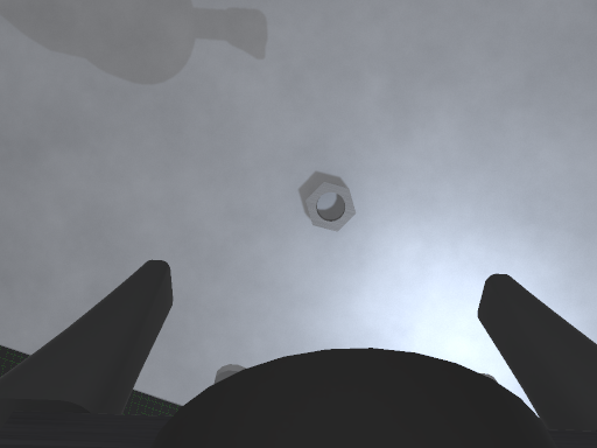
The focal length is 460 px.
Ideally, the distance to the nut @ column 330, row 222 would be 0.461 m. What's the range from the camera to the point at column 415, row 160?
Approximately 0.337 m
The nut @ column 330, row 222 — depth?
Approximately 0.329 m
